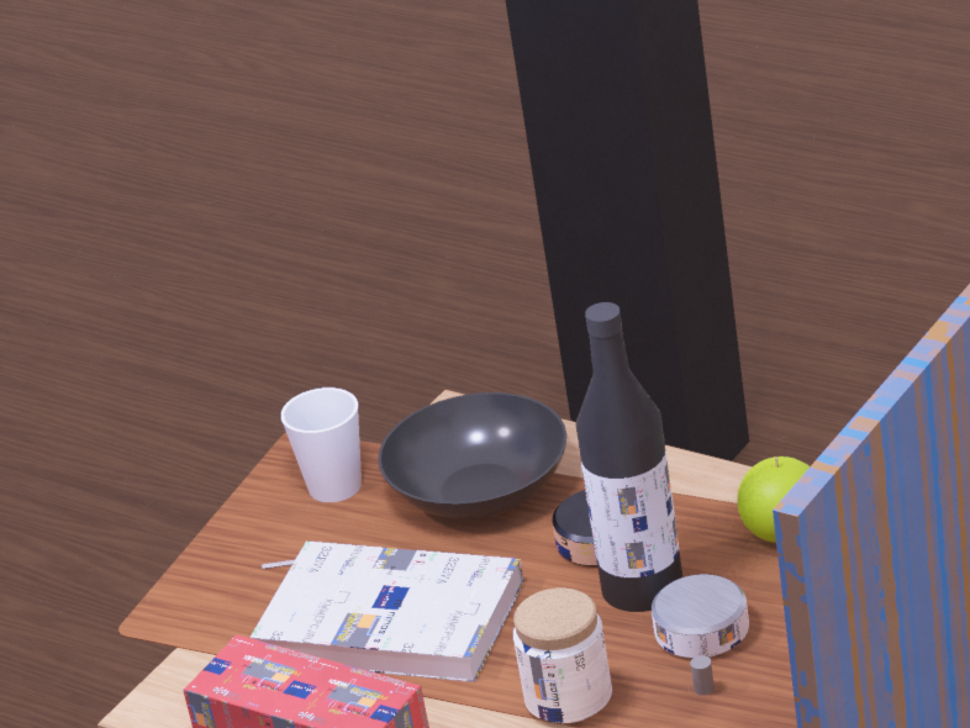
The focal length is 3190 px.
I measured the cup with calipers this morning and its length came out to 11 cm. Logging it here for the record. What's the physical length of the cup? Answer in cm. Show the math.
Physical span = 11.0 cm (from the question)
There's nothing to calculate: the length is 11.0 cm.
